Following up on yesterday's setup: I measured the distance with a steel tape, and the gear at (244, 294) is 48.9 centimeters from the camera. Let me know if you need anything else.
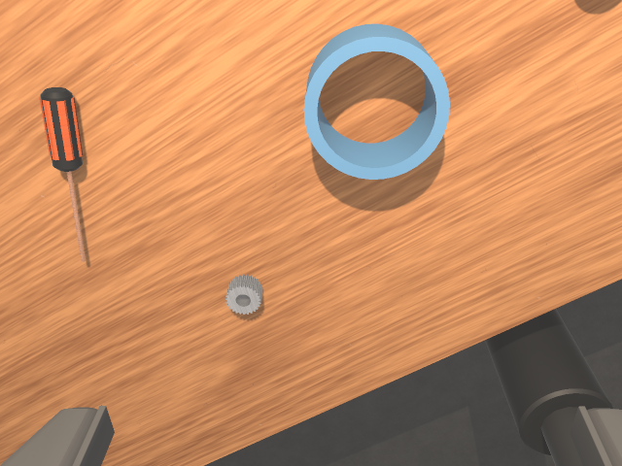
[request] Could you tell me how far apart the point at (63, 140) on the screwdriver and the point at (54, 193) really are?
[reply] 6.1 centimeters.
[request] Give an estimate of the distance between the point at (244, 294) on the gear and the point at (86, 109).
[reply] 19.1 centimeters.
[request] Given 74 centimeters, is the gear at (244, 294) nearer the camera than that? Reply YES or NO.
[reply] YES.
